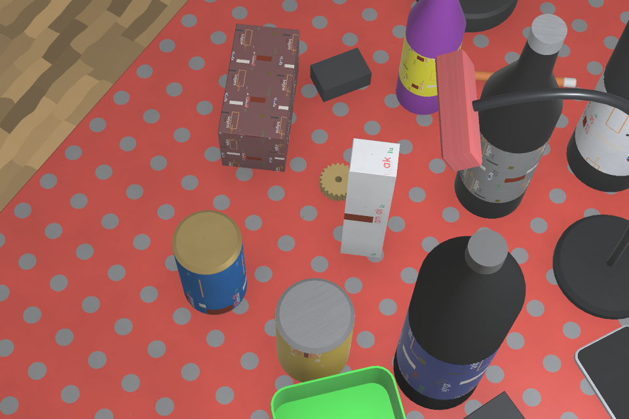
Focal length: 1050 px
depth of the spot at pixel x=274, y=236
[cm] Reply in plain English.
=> It's about 113 cm away.
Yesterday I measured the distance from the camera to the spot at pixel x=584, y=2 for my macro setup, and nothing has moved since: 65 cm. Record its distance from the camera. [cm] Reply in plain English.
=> From what you told me, 65 cm.
